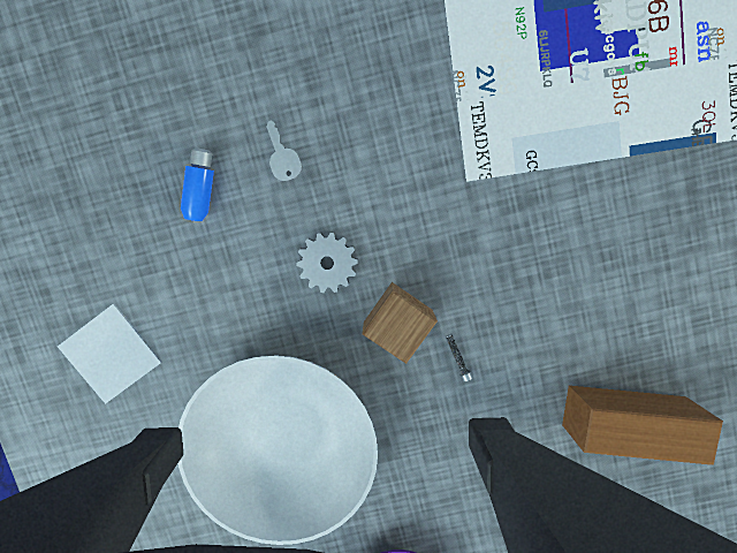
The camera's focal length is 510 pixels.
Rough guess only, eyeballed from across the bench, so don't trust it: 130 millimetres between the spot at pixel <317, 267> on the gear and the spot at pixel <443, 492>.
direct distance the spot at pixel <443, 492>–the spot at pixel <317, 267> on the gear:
216 millimetres
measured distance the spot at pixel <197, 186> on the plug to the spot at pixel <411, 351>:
196 millimetres
